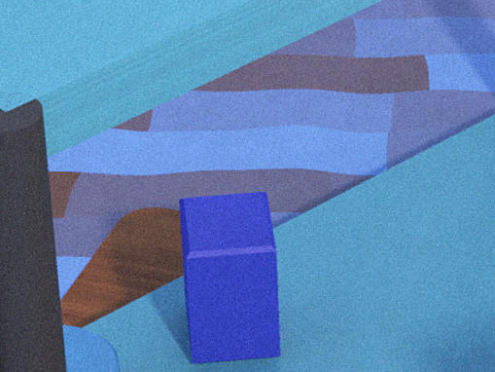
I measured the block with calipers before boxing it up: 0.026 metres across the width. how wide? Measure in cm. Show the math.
Actual size ~ 2.6 cm (from the question)
So the width is 2.6 cm.
